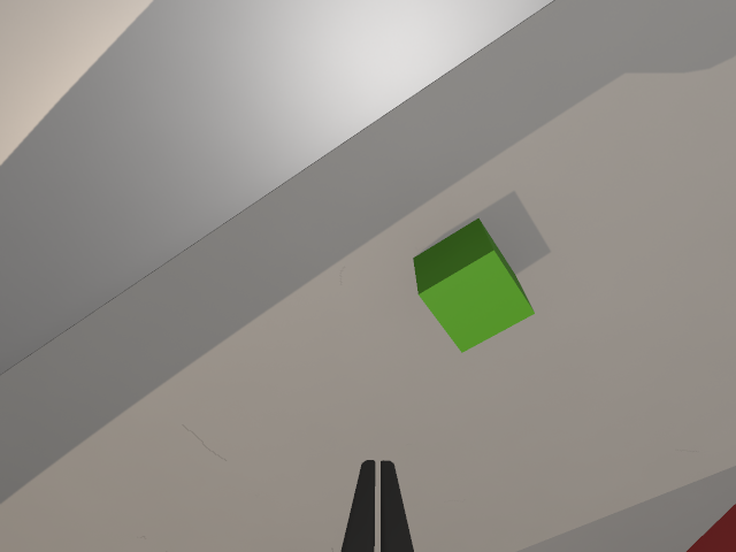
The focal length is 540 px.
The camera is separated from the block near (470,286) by 19.3 cm.
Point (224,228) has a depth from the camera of 21.7 cm.
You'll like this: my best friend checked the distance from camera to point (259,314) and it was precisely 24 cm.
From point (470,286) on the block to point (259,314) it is 9.7 cm.
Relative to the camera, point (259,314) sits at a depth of 24 cm.
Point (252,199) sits 21.7 cm from the camera.
